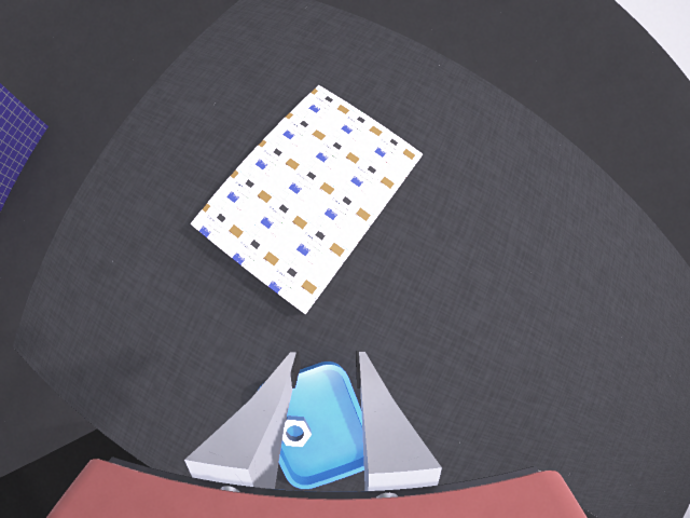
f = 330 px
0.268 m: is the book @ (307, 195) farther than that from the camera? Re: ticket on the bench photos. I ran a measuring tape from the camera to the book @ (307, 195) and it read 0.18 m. No
